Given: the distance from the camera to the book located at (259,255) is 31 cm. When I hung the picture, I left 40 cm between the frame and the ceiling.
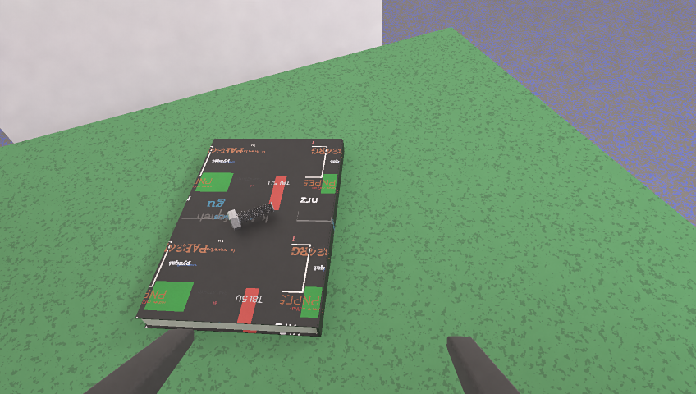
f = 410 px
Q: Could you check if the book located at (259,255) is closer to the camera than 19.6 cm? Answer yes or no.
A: no
